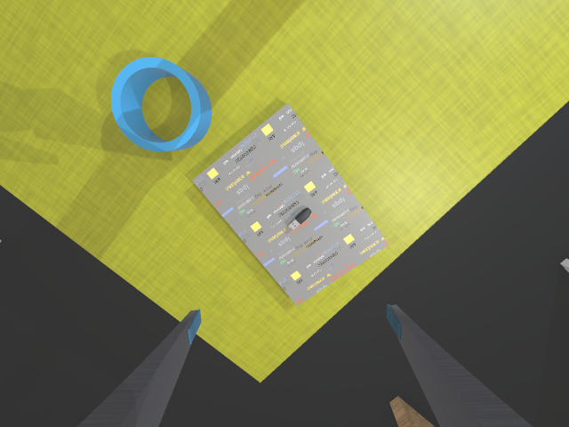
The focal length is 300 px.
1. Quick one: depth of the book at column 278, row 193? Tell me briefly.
The book at column 278, row 193 is at a depth of 0.366 m.
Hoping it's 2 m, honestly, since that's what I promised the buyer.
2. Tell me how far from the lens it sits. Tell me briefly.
The camera sees the book at column 278, row 193 at a depth of 0.366 m.
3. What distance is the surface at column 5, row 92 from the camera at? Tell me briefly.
The camera is separated from the surface at column 5, row 92 by 0.363 m.
